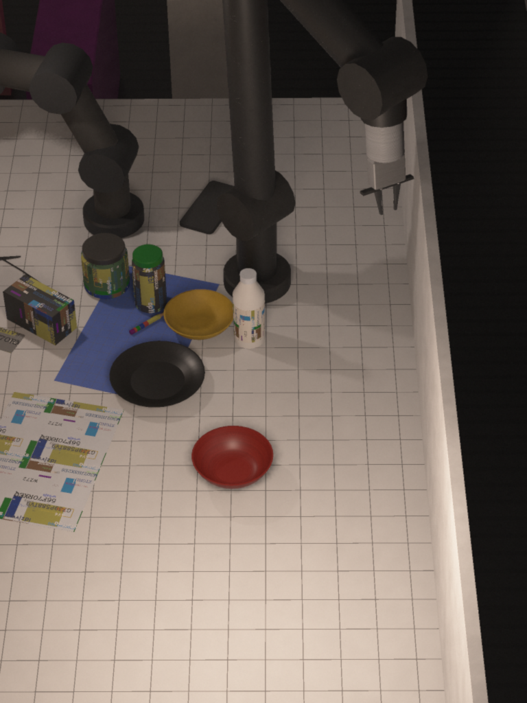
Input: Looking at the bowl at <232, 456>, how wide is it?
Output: 14 cm
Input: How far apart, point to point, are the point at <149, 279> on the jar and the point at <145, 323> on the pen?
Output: 9 cm
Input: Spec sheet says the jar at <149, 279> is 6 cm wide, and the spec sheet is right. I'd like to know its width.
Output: 6 cm
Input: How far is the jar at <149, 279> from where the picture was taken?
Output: 333 cm
